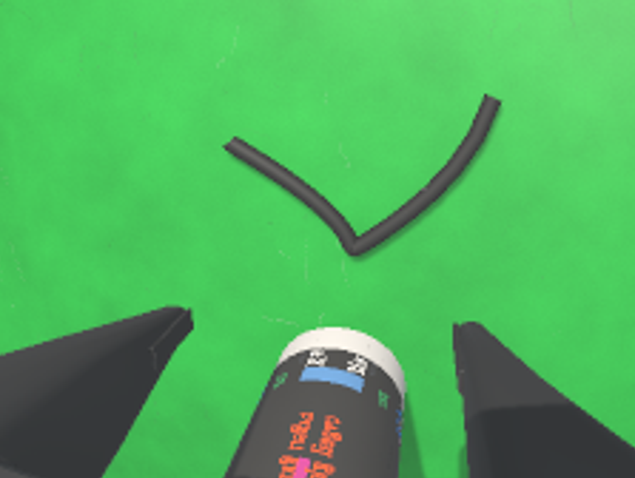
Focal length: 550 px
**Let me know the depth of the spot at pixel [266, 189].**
19 cm

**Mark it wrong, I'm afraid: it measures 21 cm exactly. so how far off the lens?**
21 cm

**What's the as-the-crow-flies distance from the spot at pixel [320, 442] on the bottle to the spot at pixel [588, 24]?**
16 cm

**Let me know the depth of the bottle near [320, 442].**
16 cm

